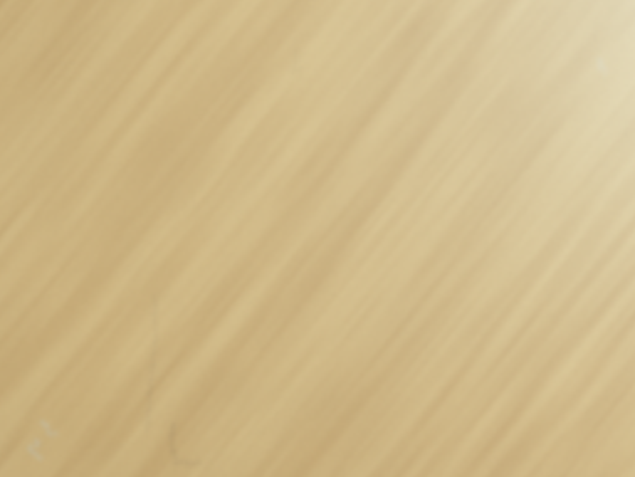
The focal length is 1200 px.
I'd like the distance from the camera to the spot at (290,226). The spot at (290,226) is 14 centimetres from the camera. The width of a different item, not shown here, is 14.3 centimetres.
14 centimetres.

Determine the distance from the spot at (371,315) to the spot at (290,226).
1.4 centimetres.

